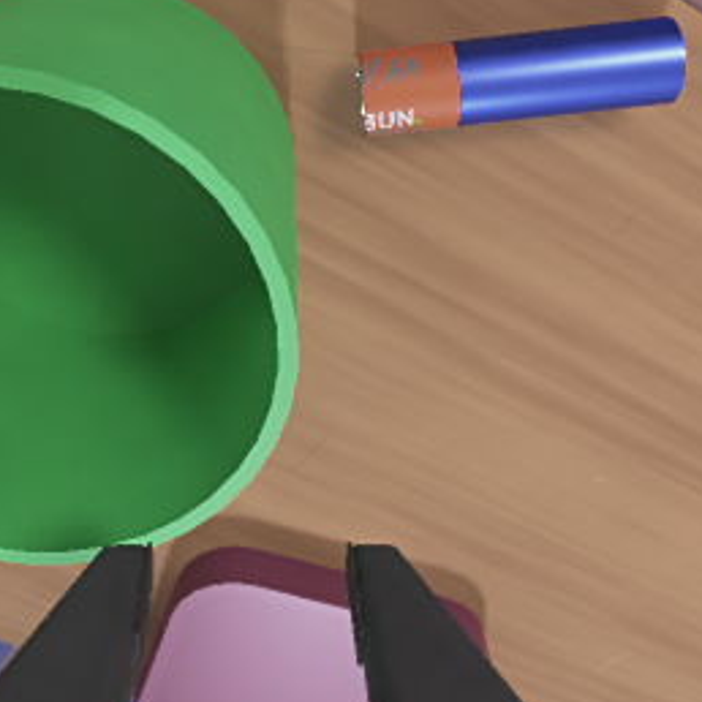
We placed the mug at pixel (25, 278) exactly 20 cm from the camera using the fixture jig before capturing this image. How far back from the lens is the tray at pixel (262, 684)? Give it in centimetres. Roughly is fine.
The camera is 29 cm from the tray at pixel (262, 684).

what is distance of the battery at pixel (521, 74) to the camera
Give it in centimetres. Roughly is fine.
The depth is 17 cm.

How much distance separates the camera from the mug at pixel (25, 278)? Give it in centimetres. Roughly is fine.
It's 20 cm, as stated.

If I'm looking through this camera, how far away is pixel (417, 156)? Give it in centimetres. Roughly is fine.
It's 19 cm away.

